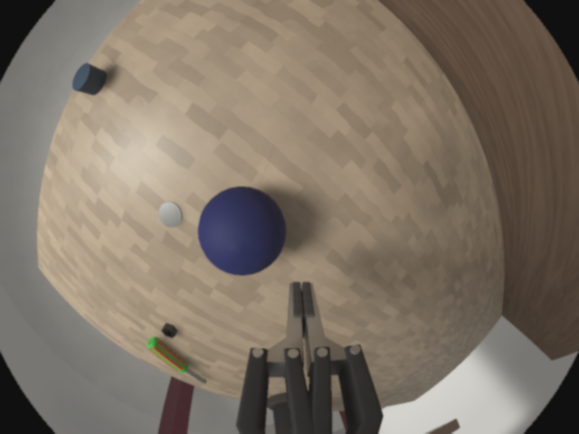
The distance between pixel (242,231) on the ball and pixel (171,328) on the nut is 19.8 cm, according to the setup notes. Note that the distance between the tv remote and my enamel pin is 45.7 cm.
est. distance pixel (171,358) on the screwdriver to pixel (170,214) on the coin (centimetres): 21.6
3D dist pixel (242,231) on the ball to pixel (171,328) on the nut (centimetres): 19.8
